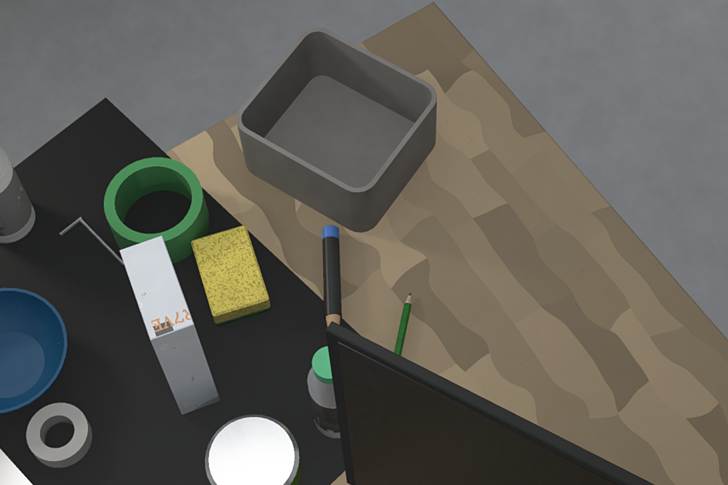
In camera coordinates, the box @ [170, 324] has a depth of 115.2cm.
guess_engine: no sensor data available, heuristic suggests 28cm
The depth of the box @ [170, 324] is 115.2cm.
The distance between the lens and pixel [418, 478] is 105.9cm.
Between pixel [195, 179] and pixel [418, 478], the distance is 44.2cm.
